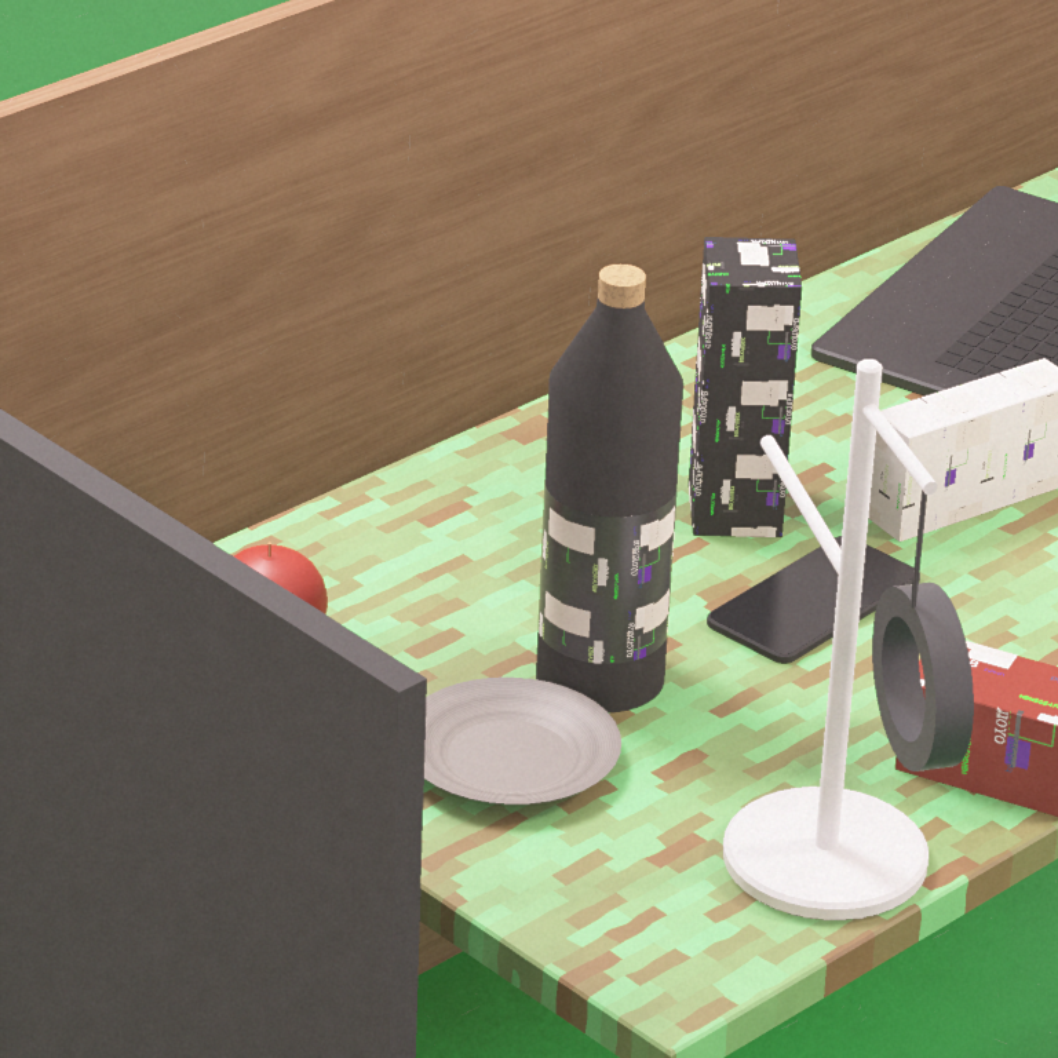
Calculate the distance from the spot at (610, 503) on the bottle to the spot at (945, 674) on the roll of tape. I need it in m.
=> 0.36 m
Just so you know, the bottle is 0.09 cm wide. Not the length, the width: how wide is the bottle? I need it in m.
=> I think there's been a mix-up: it looks like 0.09 m, not 0.09 cm.
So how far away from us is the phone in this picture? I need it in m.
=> 3.06 m
